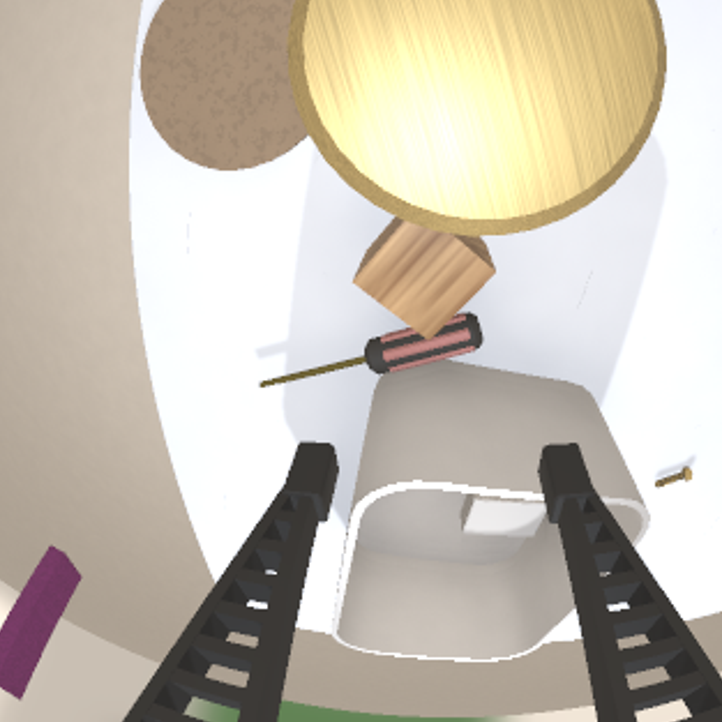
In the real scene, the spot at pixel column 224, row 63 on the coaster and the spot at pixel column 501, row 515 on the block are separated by 28.2 cm, point to point.
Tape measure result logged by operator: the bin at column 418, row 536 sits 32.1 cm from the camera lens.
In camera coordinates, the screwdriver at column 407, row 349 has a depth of 21.5 cm.
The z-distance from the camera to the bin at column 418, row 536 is 32.1 cm.
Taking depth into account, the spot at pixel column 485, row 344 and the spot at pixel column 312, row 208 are 11.4 cm apart.
